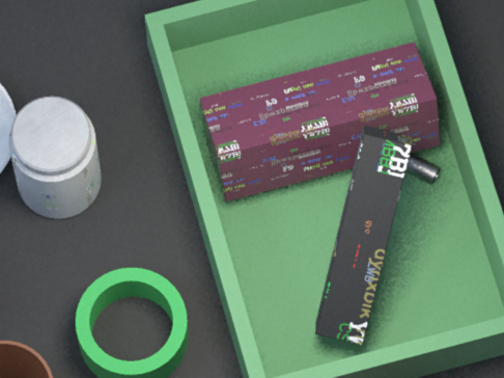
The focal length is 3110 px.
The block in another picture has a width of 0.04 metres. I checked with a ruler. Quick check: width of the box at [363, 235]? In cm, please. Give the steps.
Distance from the camera ≈ 277.6 cm
Edges: (338, 229), (387, 241)
Size in pixels = √((387 − 338)² + (241 − 229)²) = 50 px
Actual size = distance from the camera × size in pixels ÷ focal length = 277.6 × 50 ÷ 3110 = 4.5 cm
